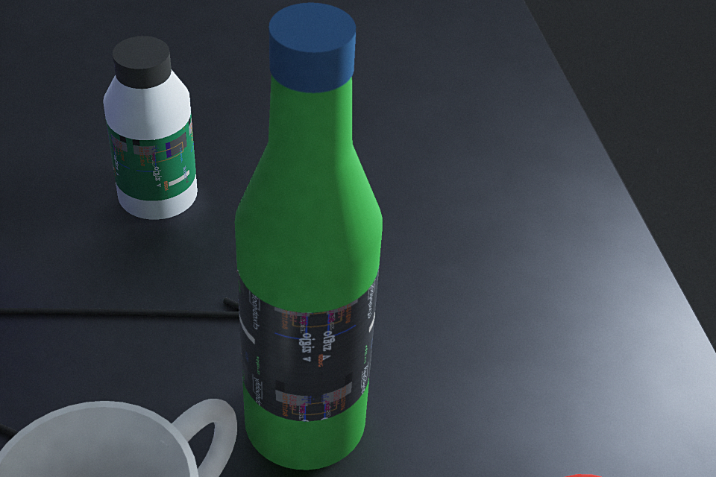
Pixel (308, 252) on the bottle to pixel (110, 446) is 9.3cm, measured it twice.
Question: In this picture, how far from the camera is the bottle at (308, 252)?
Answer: It's 30.2cm away.

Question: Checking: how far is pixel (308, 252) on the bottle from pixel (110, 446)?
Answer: From what you told me, 9.3cm.

